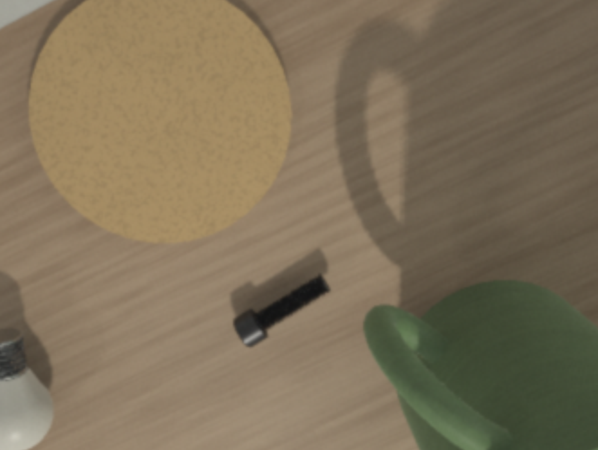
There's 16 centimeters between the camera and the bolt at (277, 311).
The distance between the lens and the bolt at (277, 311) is 16 centimeters.
